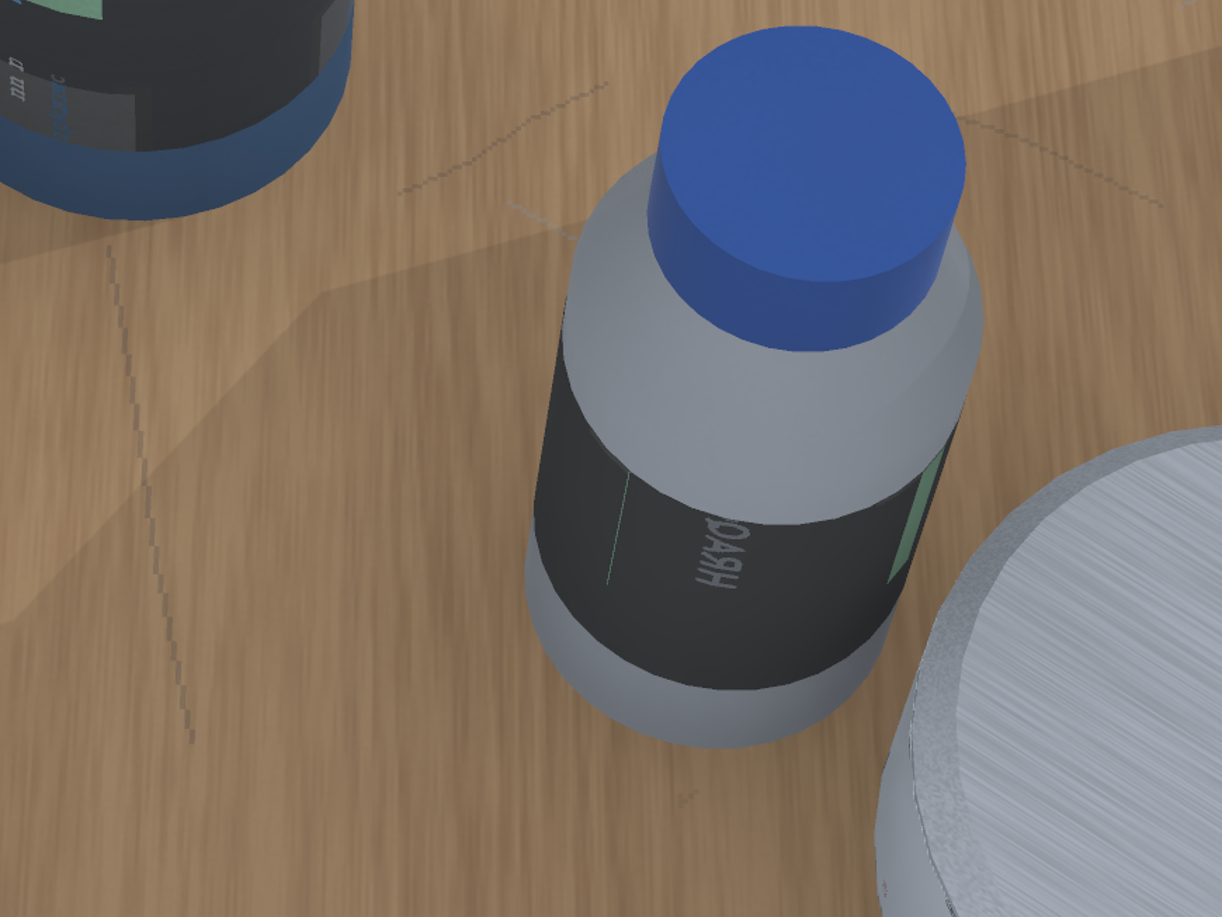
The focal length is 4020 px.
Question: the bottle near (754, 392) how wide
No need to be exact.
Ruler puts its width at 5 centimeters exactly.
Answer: 5 centimeters

